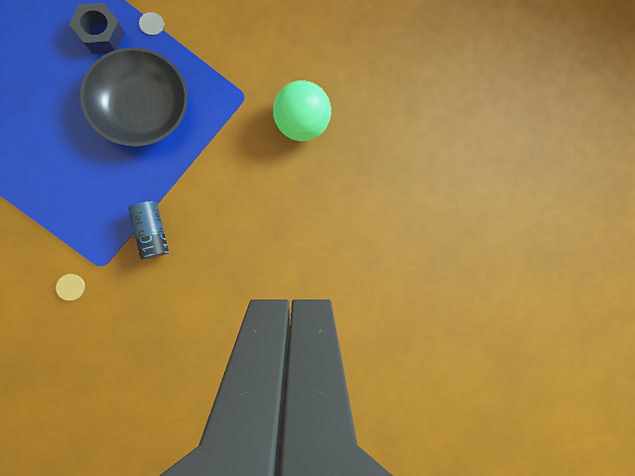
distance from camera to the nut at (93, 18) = 40 centimetres
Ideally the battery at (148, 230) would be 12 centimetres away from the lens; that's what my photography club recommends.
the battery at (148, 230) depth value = 38 centimetres
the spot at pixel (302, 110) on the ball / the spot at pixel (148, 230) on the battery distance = 18 centimetres
